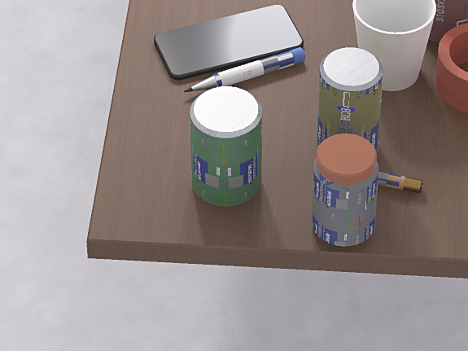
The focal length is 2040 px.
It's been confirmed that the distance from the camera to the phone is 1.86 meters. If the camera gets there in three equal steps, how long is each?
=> 0.62 meters
